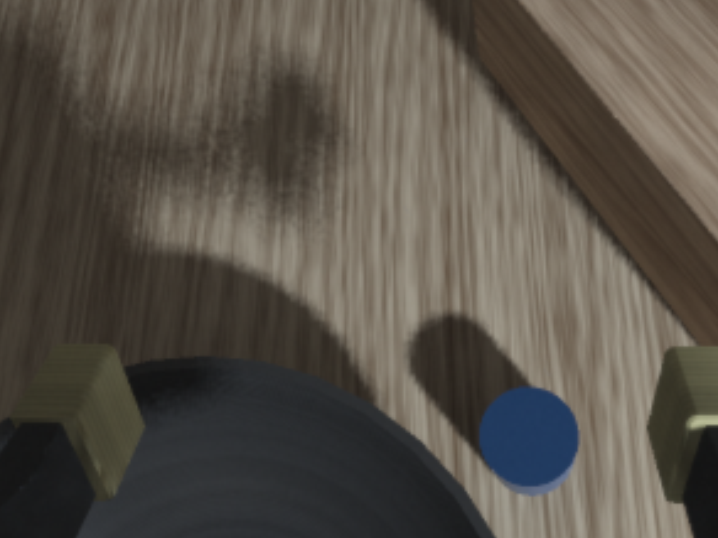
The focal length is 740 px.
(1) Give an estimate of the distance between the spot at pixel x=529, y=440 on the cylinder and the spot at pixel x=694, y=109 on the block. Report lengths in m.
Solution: 0.095
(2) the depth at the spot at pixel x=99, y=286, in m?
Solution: 0.268
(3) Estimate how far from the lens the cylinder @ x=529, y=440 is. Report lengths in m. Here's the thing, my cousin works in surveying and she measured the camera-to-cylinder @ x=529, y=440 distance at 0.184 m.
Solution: 0.184
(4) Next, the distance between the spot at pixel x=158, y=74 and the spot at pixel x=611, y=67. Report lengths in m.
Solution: 0.178
